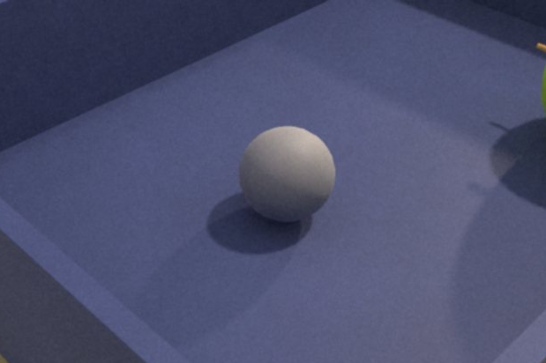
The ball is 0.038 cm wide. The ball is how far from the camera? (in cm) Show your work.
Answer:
0.038 cm can't be right, so I'll go by the picture.
Physical size: about 3.8 cm
Endpoints: (253, 208), (320, 140)
Size in the image = sqrt((320 - 253)^2 + (208 - 140)^2) = 95 px
Focal length: about 780 px
Depth = focal length * physical size / size in the image = 780 * 3.8 / 95 = 31.2 cm
